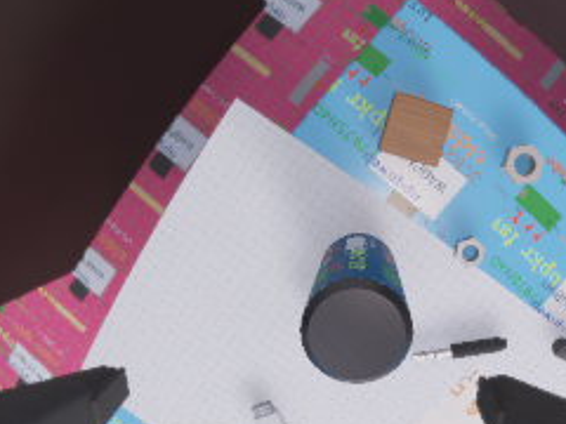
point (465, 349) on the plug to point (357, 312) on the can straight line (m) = 0.161
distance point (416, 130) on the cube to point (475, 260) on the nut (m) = 0.103
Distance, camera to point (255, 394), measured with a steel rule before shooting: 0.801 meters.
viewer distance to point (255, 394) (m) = 0.801
